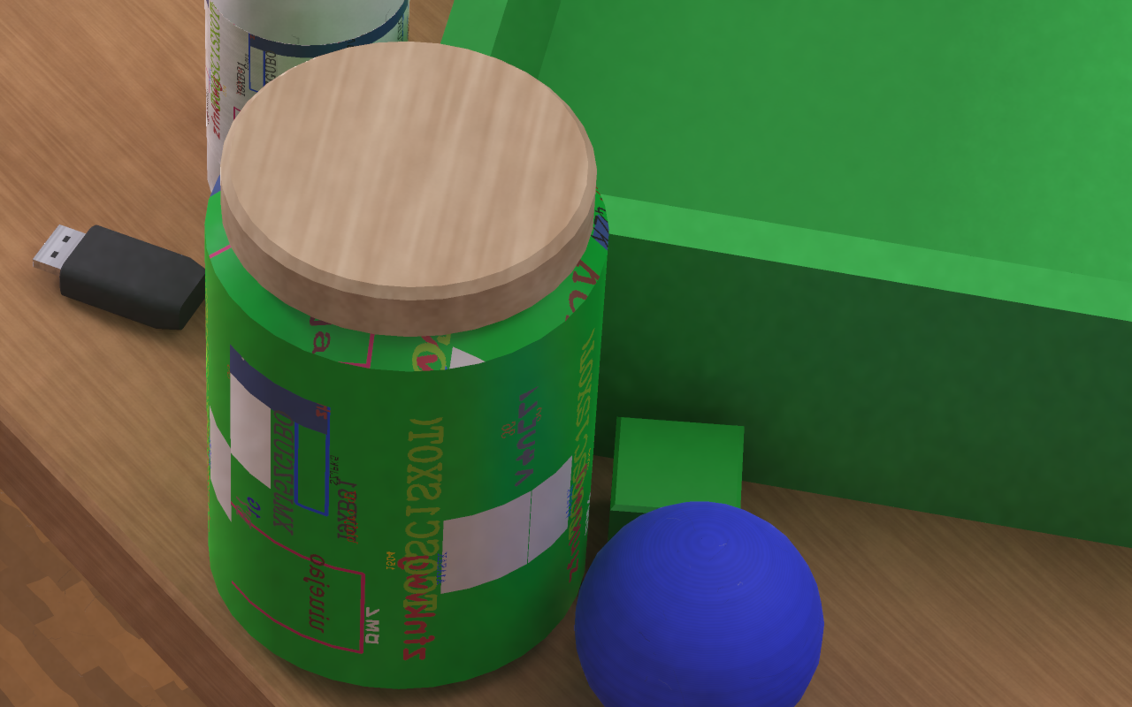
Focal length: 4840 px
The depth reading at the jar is 41 in.
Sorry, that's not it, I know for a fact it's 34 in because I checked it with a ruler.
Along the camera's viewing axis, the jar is 34 in out.
